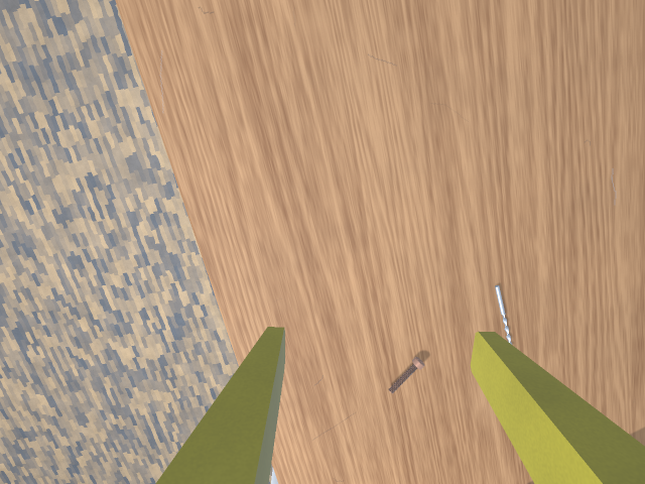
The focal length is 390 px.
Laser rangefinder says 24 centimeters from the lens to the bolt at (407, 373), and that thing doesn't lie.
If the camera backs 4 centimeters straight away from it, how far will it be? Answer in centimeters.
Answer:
That would be 28 centimeters.
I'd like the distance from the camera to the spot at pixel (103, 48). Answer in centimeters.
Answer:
Depth: 83.1 centimeters.
